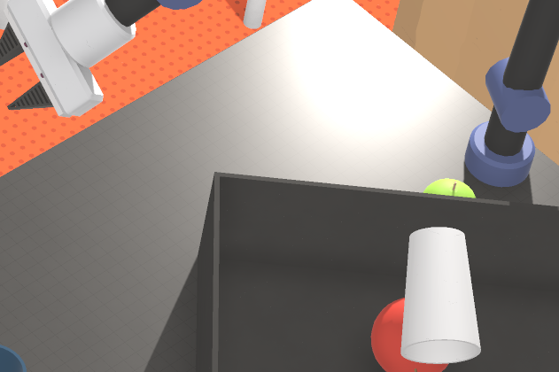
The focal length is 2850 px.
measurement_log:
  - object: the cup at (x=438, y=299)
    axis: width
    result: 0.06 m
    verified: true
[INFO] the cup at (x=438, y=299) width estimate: 0.06 m
